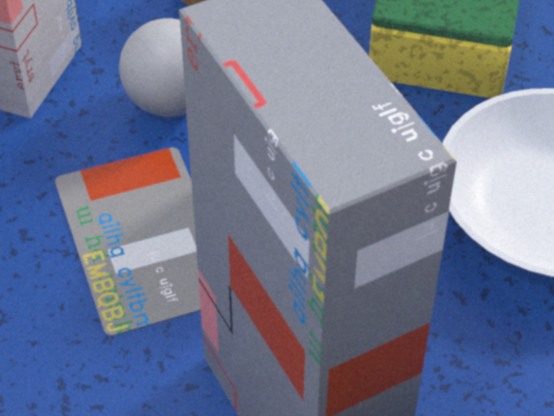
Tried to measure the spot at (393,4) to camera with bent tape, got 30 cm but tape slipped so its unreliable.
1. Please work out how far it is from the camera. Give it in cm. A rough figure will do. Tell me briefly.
Somewhere near 55 cm.
